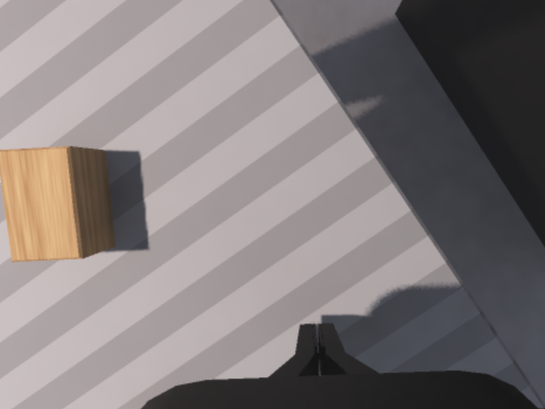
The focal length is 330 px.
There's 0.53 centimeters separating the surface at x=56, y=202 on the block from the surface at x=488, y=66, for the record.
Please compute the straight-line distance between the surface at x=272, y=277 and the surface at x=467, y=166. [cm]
76.4 centimeters or so.

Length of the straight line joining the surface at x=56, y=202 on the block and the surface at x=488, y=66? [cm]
I think there's been a mix-up: it looks like 67.5 centimeters, not 0.53 centimeters.

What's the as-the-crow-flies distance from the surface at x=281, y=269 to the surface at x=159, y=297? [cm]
It's about 6.4 centimeters.

